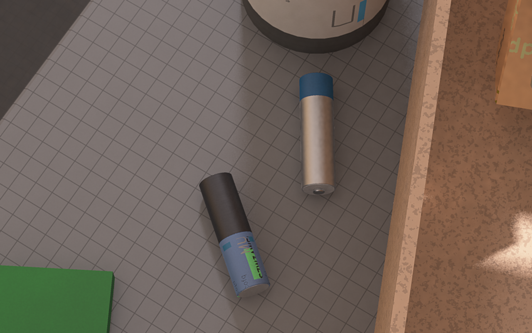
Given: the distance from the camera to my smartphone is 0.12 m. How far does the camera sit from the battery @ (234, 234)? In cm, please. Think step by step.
Physical span: about 1.4 cm
Edges: (218, 240), (250, 229)
Apparent span = sqrt((250 - 218)^2 + (240 - 229)^2) = 34 px
Focal length: about 1370 px
Depth = focal length * physical span / apparent span = 1370 * 1.4 / 34 = 56.4 cm
